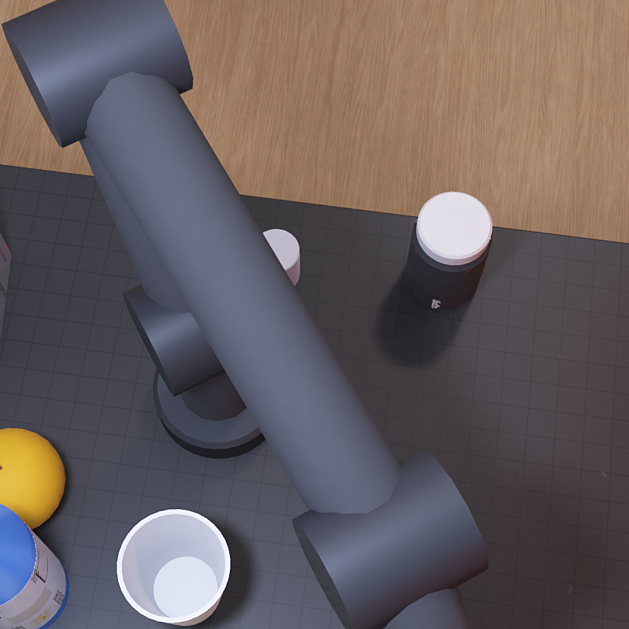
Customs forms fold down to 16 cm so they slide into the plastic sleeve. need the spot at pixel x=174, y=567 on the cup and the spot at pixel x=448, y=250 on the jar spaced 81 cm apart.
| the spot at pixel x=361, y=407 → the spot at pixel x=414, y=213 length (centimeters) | 116.3 |
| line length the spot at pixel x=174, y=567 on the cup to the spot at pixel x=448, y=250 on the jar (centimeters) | 31.3 |
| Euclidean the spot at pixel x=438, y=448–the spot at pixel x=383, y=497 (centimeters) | 31.3 |
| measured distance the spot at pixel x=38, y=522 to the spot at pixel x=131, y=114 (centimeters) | 36.6 |
